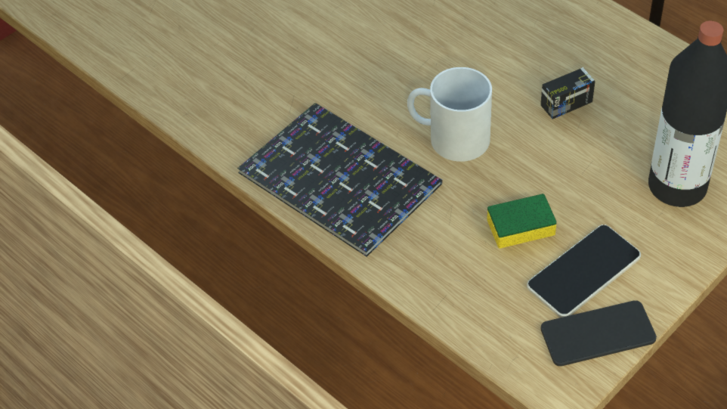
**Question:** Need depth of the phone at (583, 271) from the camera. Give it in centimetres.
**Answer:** 177

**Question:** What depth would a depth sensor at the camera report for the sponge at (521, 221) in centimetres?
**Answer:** 180

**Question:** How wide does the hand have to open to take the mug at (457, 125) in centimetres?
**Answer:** 11

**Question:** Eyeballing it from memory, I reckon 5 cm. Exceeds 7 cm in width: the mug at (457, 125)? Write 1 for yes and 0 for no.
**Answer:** 1

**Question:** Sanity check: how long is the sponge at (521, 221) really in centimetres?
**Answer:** 9

